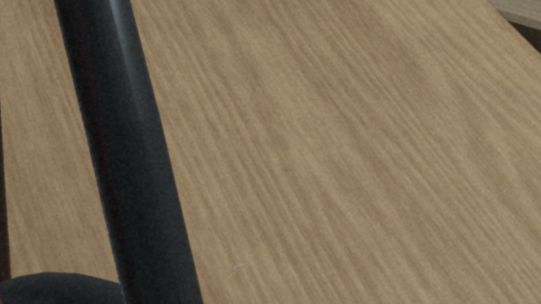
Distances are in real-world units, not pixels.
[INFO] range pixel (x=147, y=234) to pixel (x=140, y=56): 1.8 cm
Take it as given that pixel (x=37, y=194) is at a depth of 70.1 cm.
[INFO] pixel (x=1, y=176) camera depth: 45.3 cm
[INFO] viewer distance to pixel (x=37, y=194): 70.1 cm
